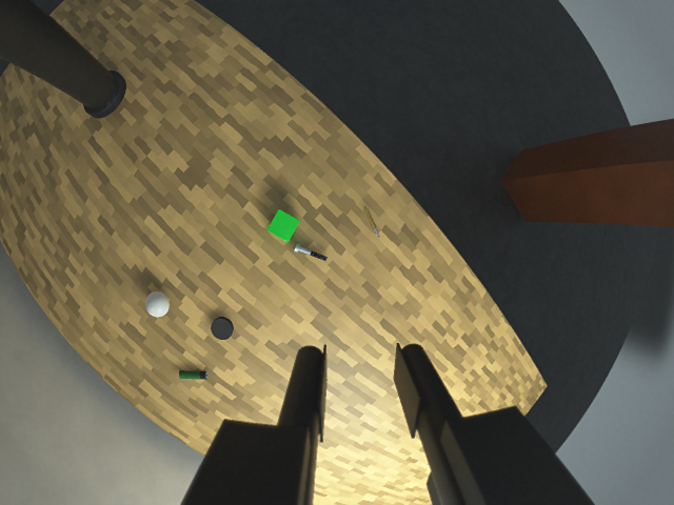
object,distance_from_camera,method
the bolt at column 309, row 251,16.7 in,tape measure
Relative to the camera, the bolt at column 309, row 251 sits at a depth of 16.7 in.
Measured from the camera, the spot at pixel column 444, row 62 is 54.9 in away.
